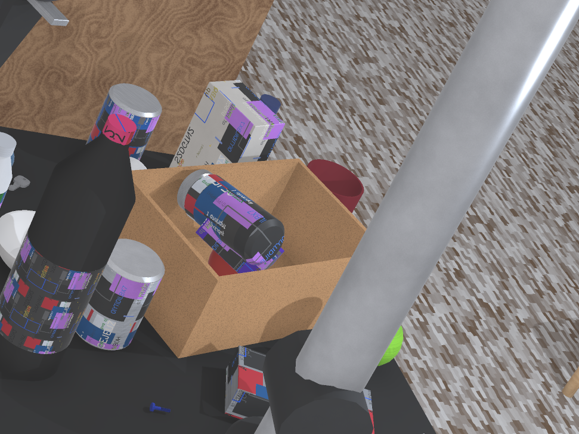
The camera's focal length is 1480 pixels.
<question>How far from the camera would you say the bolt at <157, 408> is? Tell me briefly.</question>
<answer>Close to 1.62 m.</answer>
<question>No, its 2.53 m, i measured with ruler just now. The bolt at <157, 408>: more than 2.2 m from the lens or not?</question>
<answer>yes</answer>
